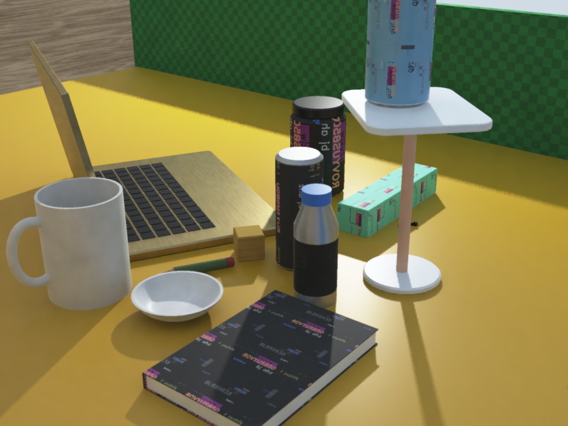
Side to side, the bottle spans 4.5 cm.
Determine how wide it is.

4.5 cm

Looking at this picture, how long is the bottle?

12.6 cm

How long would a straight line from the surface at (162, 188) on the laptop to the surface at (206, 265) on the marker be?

24.8 cm

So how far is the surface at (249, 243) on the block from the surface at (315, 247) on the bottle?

14.1 cm

